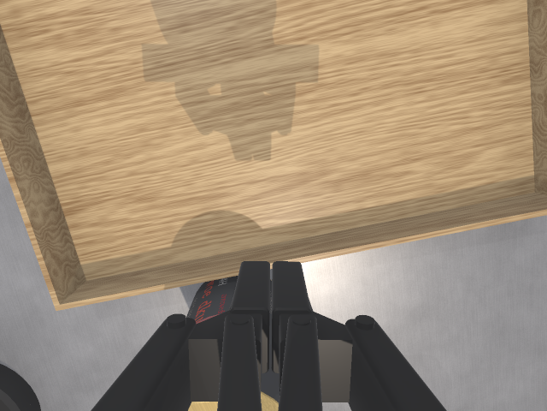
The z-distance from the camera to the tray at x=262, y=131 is 23.5 cm.
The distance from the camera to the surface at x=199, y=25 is 22.1 cm.
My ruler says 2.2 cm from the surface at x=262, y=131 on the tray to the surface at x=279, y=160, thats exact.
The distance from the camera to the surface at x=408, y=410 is 6.6 cm.
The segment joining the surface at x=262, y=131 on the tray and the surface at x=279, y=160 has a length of 2.2 cm.
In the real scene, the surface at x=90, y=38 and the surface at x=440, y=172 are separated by 24.3 cm, point to point.
